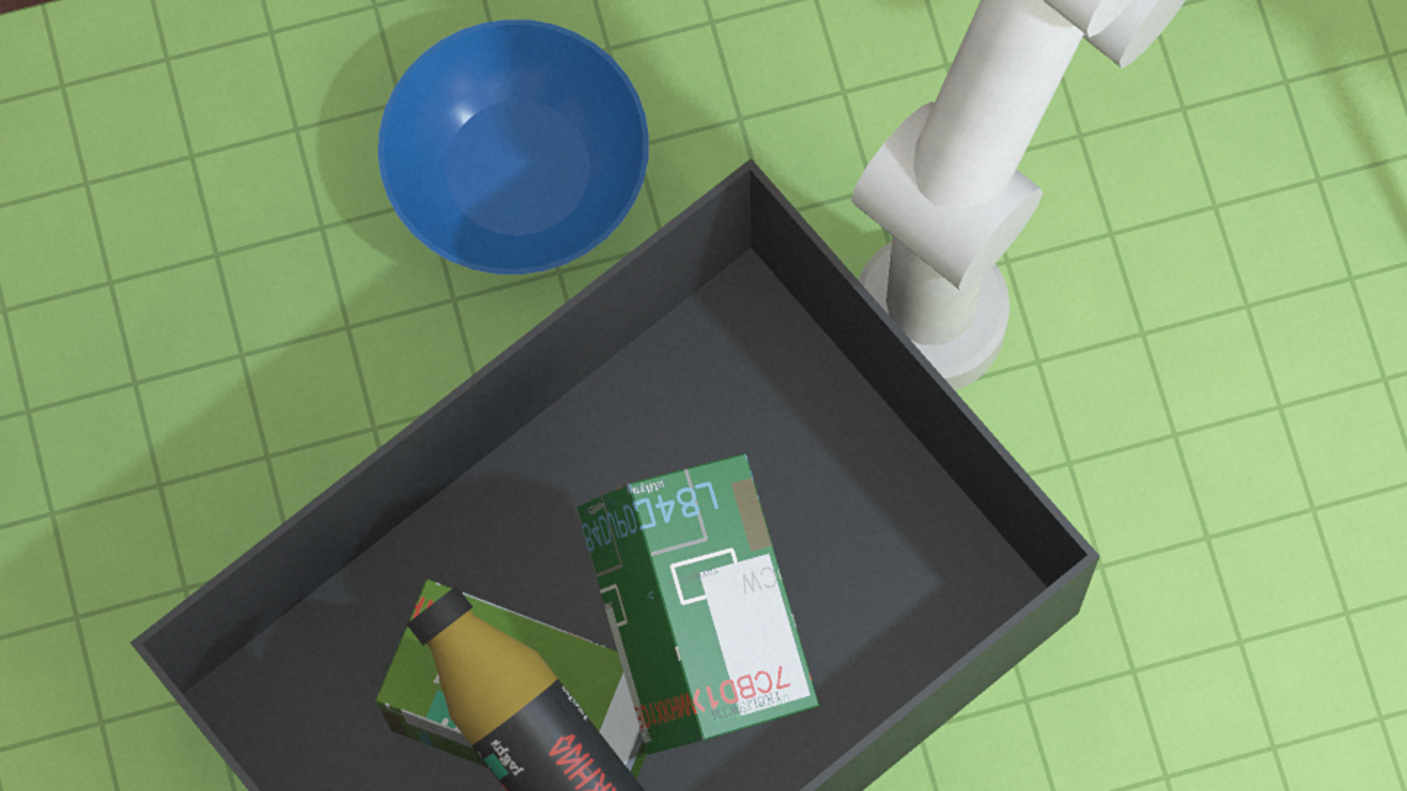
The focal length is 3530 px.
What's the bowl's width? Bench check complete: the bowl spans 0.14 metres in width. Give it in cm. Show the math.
Real size ≈ 14.0 cm, as given
Answer: 14.0 cm
